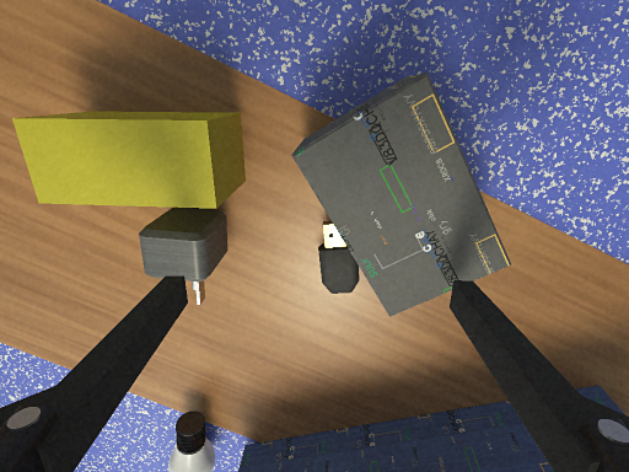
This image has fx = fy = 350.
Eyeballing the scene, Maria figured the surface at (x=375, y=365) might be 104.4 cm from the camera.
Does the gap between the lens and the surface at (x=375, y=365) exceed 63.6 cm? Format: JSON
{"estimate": false}
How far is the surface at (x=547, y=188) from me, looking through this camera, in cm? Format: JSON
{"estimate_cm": 15.4}
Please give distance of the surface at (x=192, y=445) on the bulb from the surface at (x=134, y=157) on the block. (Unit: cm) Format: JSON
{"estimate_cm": 17.3}
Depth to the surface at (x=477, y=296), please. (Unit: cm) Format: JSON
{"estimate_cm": 10.5}
